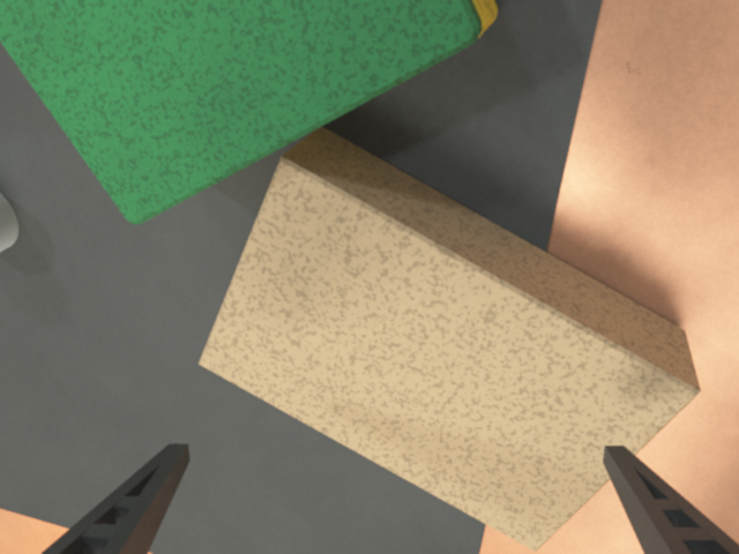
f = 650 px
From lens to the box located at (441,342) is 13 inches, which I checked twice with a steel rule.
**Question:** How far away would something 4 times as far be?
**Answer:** 52 inches

